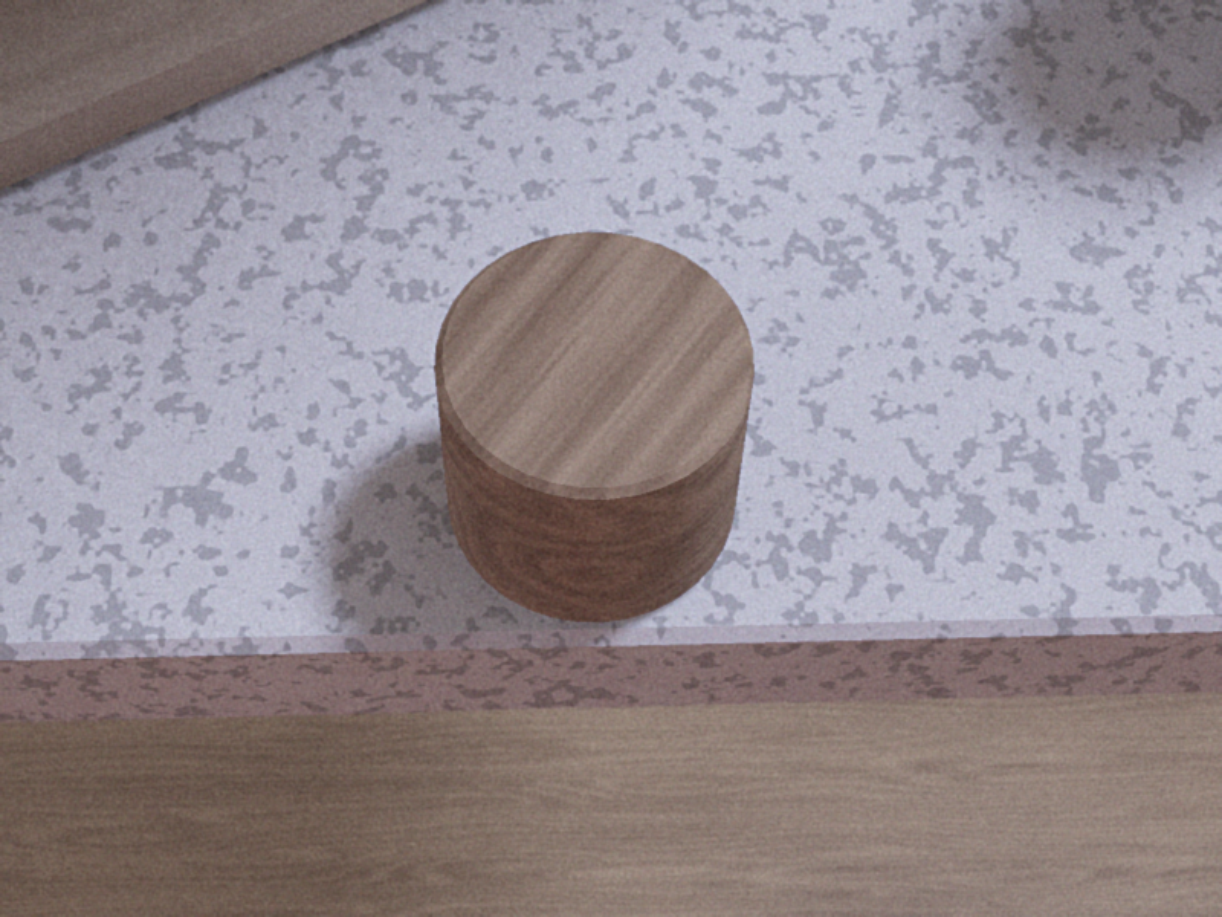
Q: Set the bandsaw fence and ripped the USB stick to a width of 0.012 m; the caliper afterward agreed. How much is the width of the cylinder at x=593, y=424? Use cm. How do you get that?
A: Distance ≈ 28.9 cm
Endpoints: (440, 427), (746, 427)
Apparent span = 746 - 440 = 306 px
Focal length ≈ 2060 px
Actual span = distance * apparent span / focal length = 28.9 * 306 / 2060 = 4.3 cm
